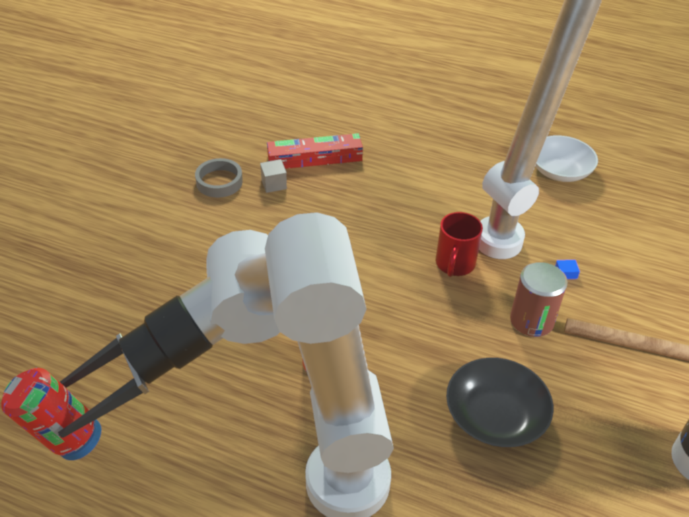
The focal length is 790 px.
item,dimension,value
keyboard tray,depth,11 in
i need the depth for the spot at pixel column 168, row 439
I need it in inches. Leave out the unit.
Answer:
46.2
